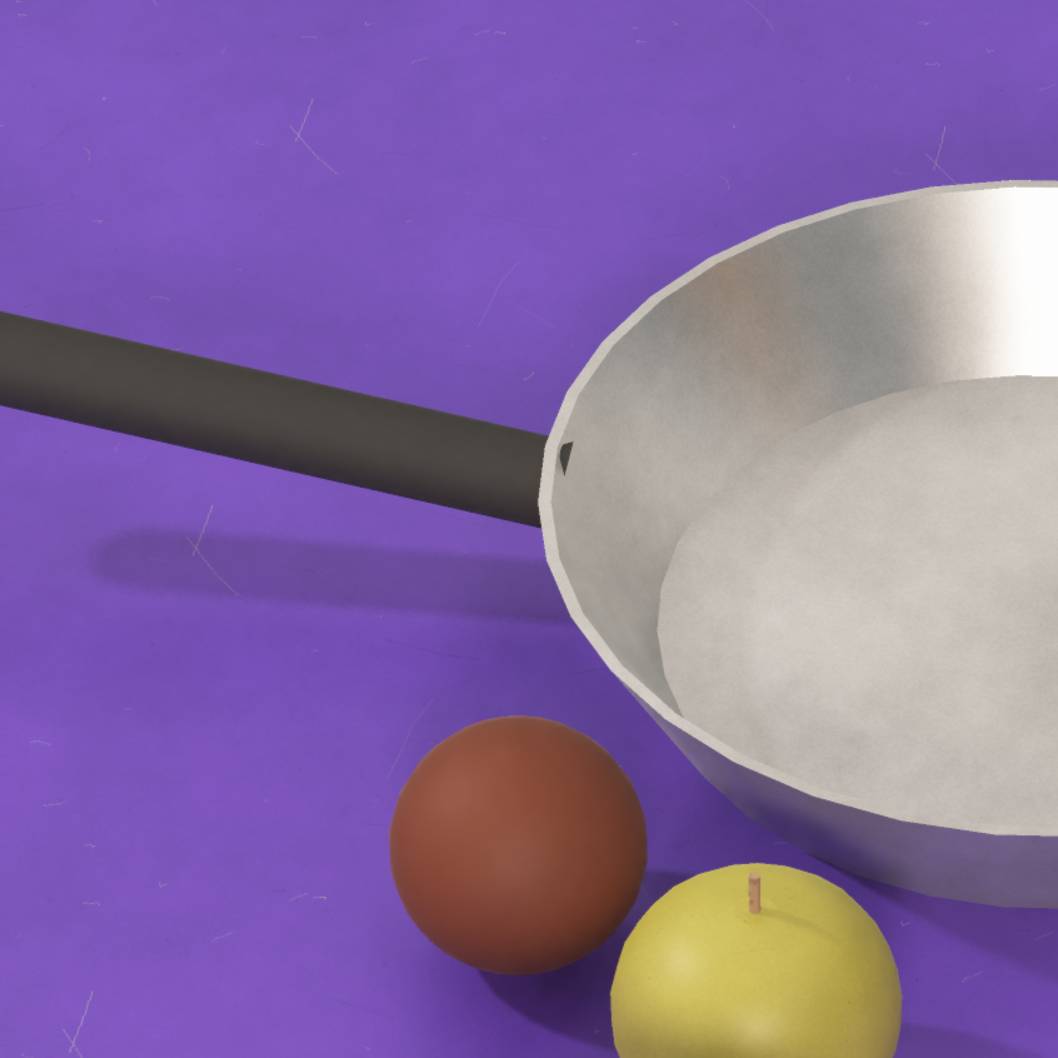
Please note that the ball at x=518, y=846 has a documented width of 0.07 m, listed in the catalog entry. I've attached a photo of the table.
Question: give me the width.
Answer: 0.07 m

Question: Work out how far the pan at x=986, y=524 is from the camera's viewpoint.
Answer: approx. 1.76 m

